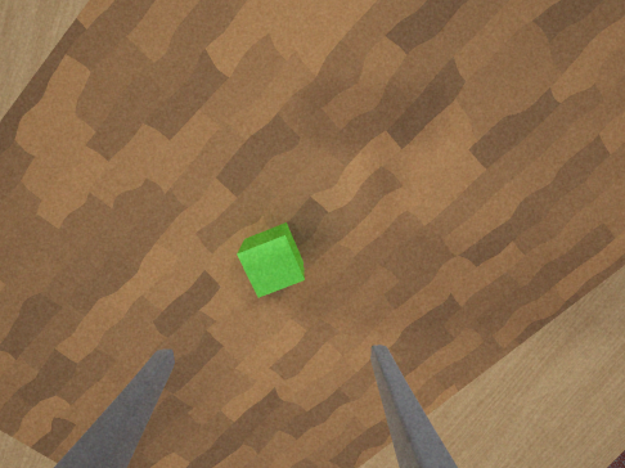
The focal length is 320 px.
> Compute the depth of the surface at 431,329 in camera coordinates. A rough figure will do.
8 in, roughly.
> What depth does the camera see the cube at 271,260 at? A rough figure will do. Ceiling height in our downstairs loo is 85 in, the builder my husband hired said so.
The cube at 271,260 sits about 6 in away.
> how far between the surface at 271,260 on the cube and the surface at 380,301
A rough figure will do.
About 3 in, straight-line.
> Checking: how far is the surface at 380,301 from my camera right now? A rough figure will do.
Somewhere near 8 in.
